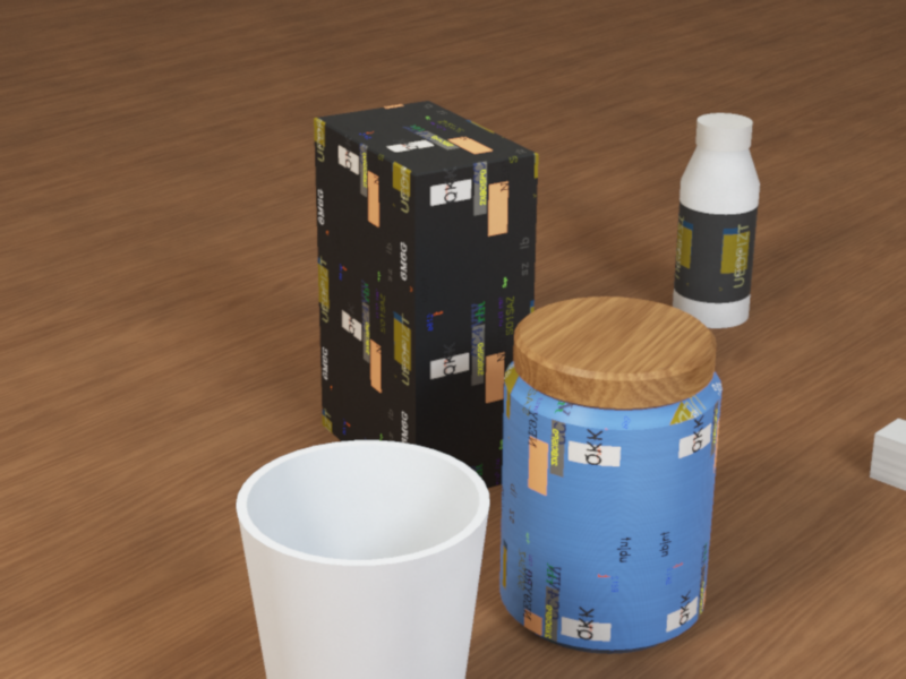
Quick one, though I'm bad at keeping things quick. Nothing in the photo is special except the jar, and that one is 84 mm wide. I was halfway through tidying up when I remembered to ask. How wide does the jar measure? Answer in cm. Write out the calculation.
Physical size = 8.4 cm (your figure)
There's nothing to calculate: the width is 8.4 cm.
